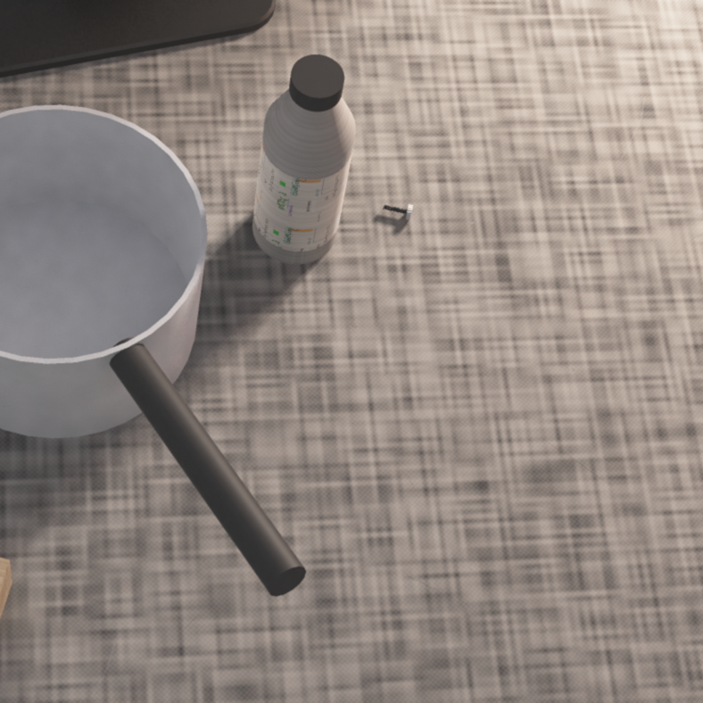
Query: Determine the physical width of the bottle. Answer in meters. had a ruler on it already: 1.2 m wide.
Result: That 1.2 m doesn't fit this picture. I'd estimate 0.052 m.
